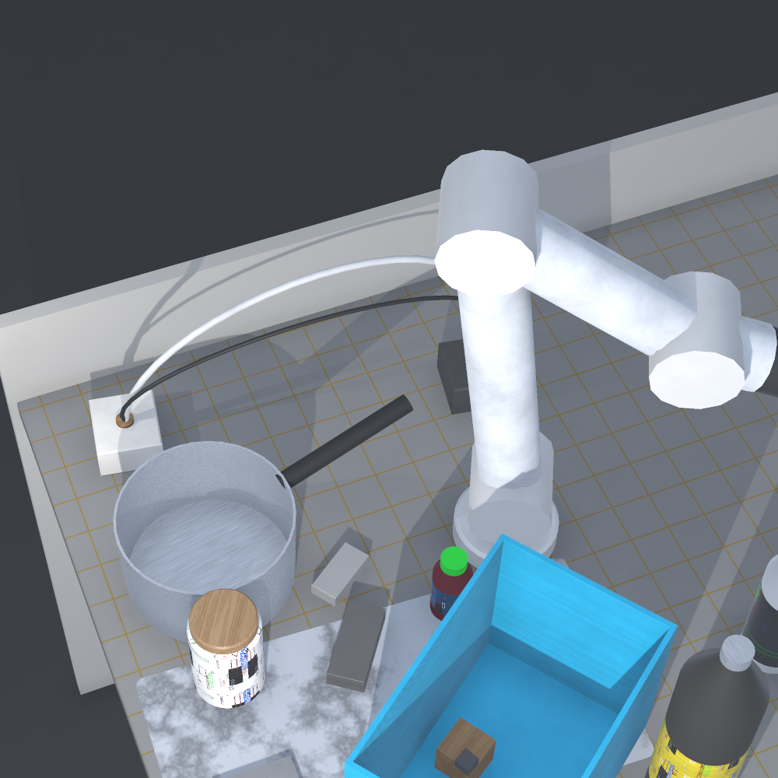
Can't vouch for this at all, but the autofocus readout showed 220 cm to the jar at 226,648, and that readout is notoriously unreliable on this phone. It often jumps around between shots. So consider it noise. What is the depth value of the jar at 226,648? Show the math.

Actual size ≈ 7.7 cm
Edges: (189, 650), (263, 645)
Apparent size = √((263 − 189)² + (650 − 645)²) = 74 px
Focal length ≈ 1750 px
Depth = focal length × actual size ÷ apparent size = 1750 × 7.7 ÷ 74 = 182.1 cm
